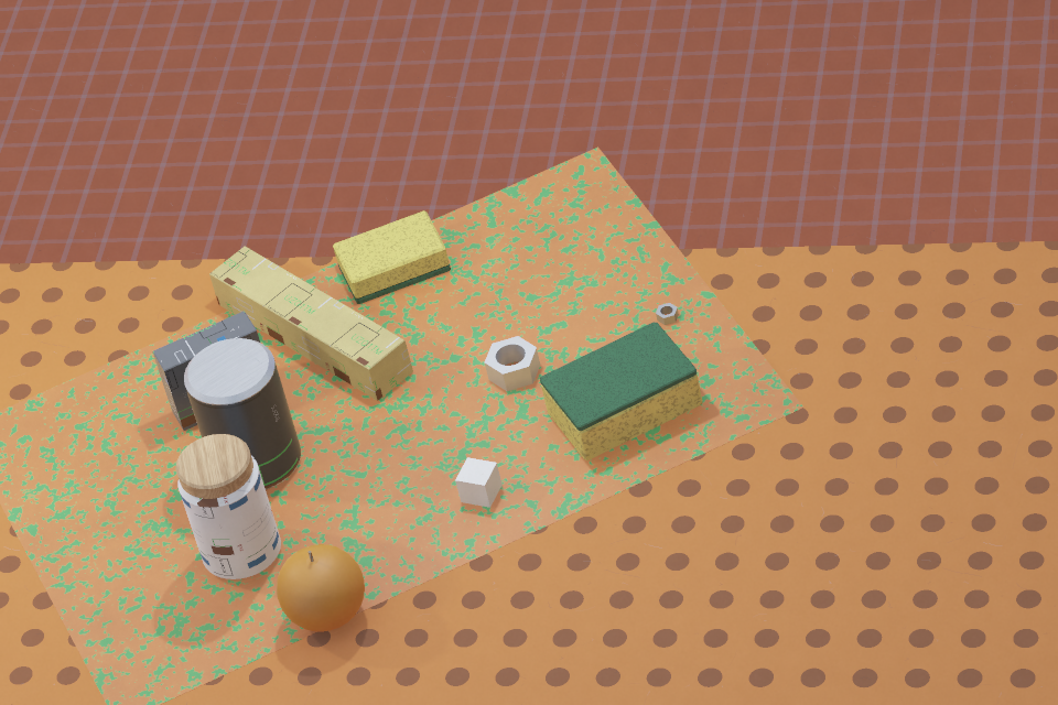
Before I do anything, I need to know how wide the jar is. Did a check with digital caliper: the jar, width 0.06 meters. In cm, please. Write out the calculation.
True span = 6.0 cm, as given
There's nothing to calculate: the width is 6.0 cm.
